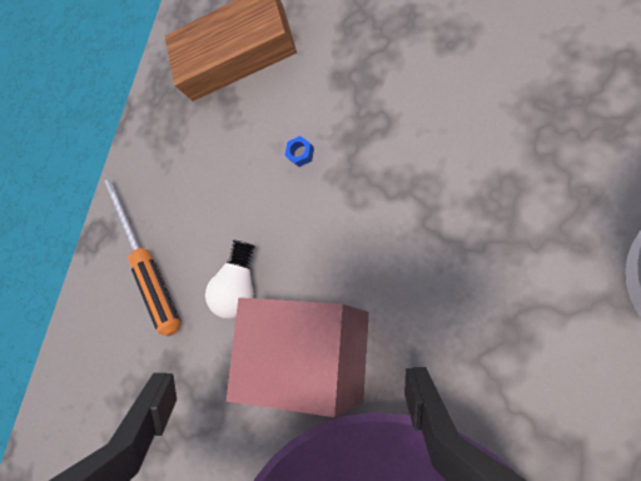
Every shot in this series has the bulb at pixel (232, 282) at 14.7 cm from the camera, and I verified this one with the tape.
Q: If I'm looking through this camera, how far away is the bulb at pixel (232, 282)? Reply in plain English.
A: The depth is 14.7 cm.
